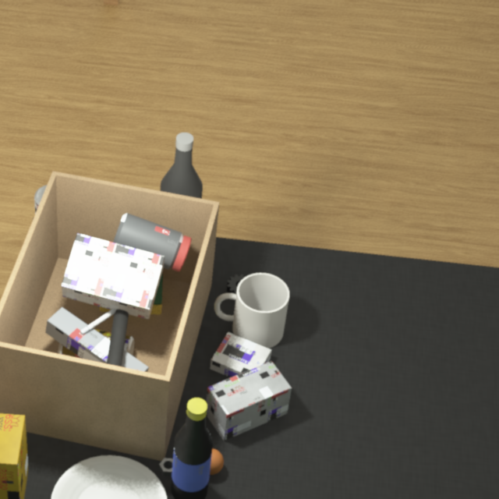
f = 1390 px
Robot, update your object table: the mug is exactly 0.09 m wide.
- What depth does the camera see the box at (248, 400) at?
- The camera is separated from the box at (248, 400) by 1.84 m.
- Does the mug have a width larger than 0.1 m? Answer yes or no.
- no
